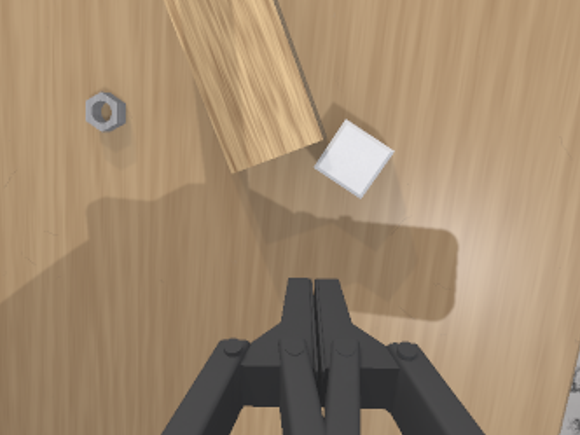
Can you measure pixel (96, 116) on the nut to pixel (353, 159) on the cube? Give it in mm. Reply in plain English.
Measured point to point, pixel (96, 116) on the nut and pixel (353, 159) on the cube are 100 mm apart.
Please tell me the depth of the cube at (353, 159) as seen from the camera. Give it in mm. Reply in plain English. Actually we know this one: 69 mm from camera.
Seen from the camera, the cube at (353, 159) lies at a depth of 69 mm.
